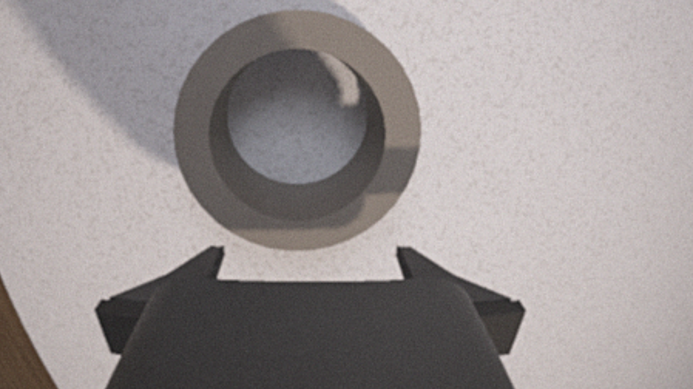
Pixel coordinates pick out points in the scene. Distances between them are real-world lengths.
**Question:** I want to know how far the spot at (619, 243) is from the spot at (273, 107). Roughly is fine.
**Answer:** 11 inches

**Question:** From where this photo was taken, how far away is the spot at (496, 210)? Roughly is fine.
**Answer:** 10 inches

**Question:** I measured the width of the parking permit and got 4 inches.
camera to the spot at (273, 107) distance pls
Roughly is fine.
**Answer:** 8 inches

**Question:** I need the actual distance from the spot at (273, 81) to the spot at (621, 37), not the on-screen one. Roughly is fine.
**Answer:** 9 inches

